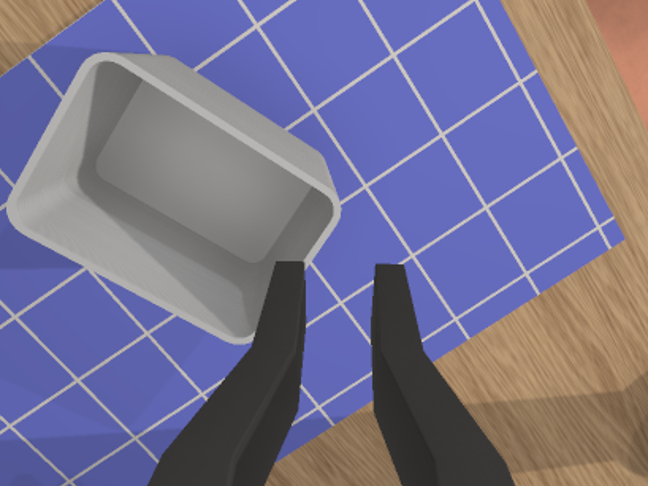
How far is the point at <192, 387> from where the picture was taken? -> about 12.7 inches
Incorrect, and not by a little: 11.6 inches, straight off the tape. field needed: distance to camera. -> 11.6 inches
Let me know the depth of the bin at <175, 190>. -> about 10.2 inches
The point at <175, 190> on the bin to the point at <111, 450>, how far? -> about 5.9 inches
